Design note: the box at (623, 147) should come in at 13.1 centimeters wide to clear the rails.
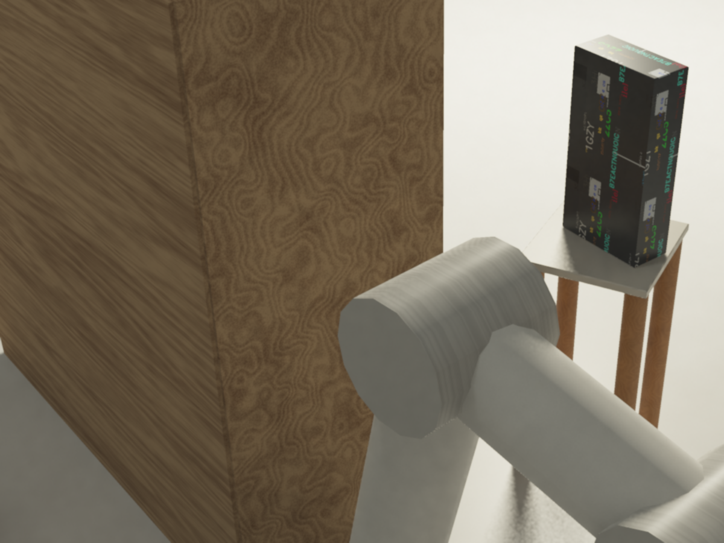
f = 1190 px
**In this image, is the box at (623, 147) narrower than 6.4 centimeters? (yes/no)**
No

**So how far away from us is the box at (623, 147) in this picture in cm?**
98.2 centimeters

